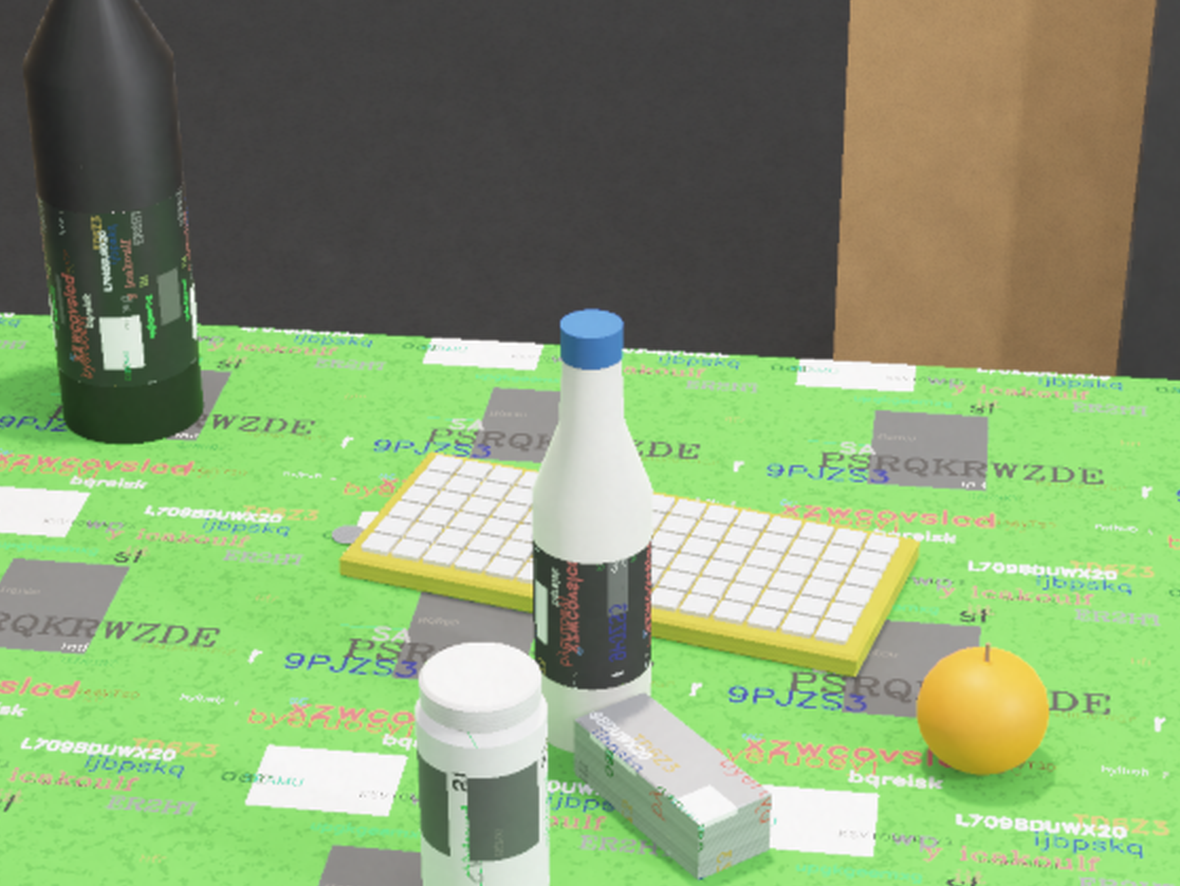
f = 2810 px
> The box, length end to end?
11 cm.
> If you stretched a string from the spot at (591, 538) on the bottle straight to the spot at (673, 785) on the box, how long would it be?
13 cm.
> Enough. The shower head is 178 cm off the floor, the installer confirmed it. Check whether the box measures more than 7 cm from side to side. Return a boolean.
False
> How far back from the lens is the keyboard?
156 cm.
